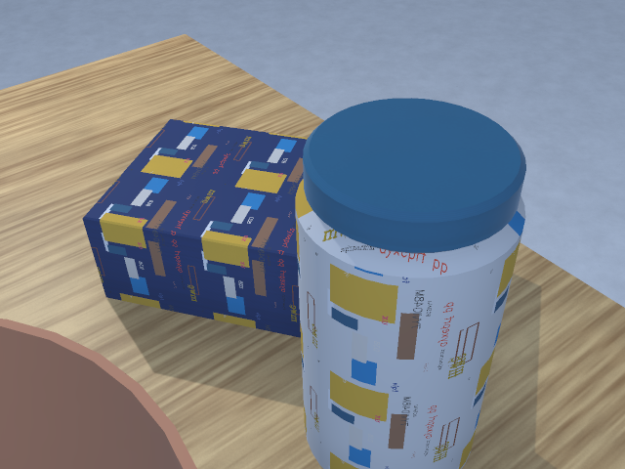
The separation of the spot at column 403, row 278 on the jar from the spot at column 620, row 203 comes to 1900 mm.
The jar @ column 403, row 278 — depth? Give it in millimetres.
About 230 mm
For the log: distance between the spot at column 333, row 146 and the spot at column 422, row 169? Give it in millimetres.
About 35 mm
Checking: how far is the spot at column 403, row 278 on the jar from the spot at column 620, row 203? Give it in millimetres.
1900 mm
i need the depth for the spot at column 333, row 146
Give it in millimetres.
About 250 mm
